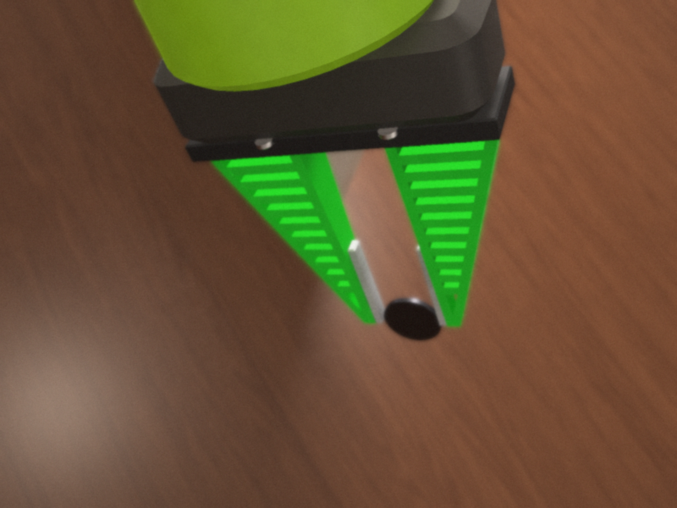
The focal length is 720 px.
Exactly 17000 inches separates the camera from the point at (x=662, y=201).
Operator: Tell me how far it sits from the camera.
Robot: I think there's been a mix-up: it looks like 57 inches, not 17000 inches.
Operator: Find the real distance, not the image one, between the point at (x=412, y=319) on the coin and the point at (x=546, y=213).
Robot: Approximately 48 inches
